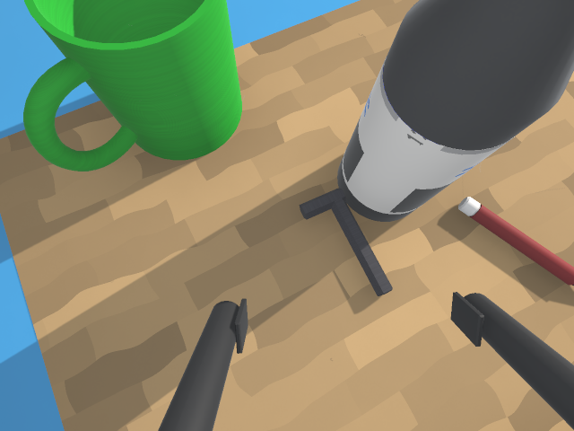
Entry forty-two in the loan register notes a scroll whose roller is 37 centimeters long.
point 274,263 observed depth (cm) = 17.7
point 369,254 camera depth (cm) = 17.2
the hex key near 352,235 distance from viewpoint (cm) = 17.5
